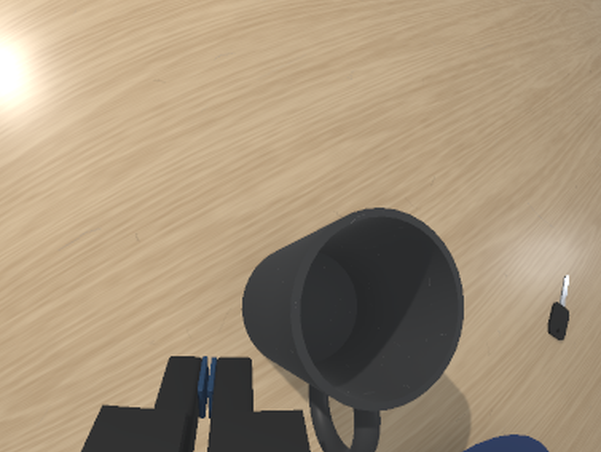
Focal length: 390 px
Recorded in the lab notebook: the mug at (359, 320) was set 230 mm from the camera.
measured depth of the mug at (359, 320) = 230 mm
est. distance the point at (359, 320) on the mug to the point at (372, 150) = 115 mm
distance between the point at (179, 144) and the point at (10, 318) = 148 mm
